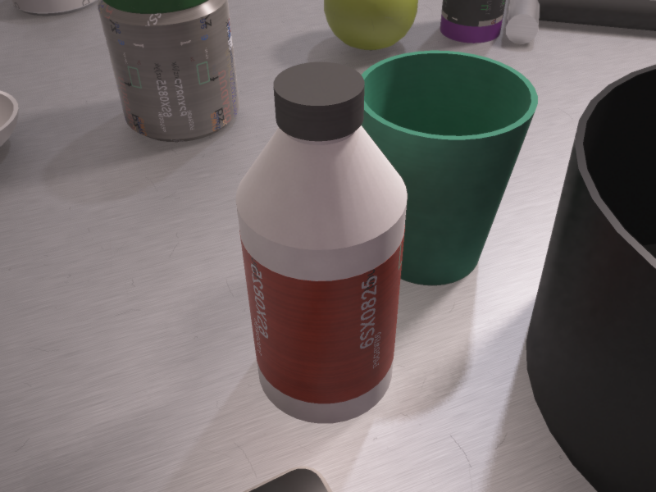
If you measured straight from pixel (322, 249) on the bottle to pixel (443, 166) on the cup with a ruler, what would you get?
Around 9.3 cm.
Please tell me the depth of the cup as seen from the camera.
Estimated at 29.2 cm.
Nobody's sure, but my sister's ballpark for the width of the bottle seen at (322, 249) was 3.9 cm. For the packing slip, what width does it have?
Around 6.1 cm, I'd say.
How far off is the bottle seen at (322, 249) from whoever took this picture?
22.5 cm from the camera.
